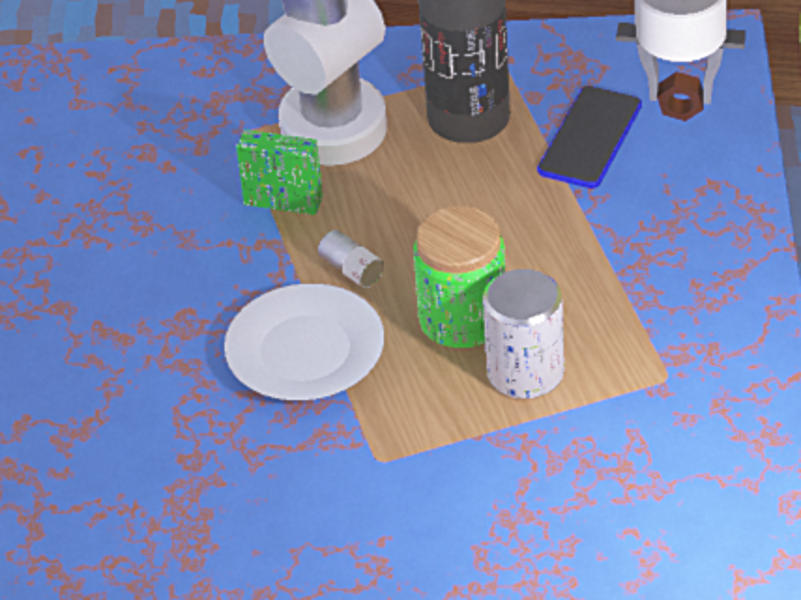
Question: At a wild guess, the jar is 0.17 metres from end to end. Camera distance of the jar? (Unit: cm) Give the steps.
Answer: True size ≈ 13.7 cm
Edges: (459, 206), (459, 346)
Size in the image = 346 − 206 = 140 px
Focal length ≈ 3010 px
Distance = focal length × true size / size in the image = 3010 × 13.7 / 140 = 294.6 cm
